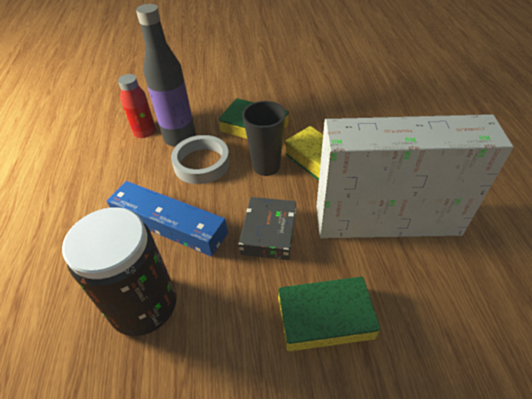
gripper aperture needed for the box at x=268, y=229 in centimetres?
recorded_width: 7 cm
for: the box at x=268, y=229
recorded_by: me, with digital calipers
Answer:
7 cm.
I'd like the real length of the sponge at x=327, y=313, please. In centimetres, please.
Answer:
About 10.8 cm.
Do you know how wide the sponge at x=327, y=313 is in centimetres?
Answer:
About 7.3 cm.
